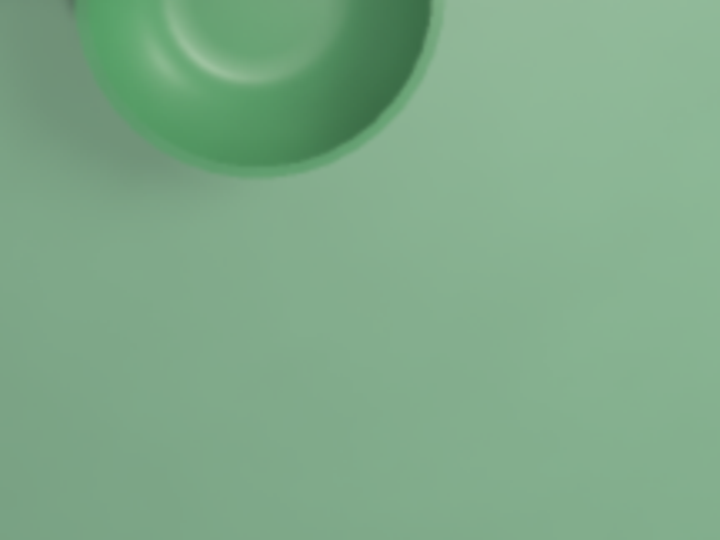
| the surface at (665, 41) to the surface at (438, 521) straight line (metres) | 0.163 |
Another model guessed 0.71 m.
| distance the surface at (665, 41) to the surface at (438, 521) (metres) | 0.163 |
